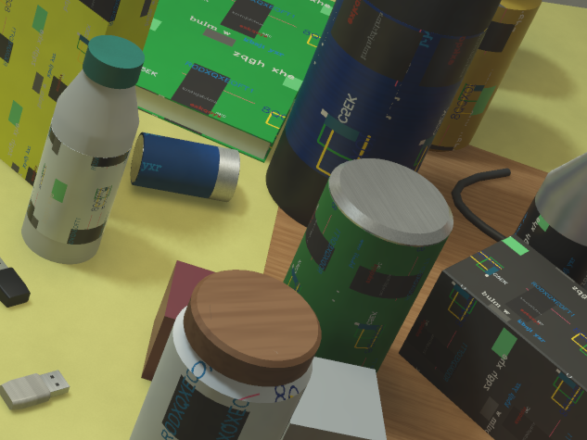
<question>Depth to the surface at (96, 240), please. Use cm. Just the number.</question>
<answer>73.7</answer>
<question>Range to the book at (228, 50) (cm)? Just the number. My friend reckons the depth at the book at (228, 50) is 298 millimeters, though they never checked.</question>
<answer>93.8</answer>
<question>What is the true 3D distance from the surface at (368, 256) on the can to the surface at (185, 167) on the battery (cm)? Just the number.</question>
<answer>18.4</answer>
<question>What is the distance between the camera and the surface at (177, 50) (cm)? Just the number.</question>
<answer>91.6</answer>
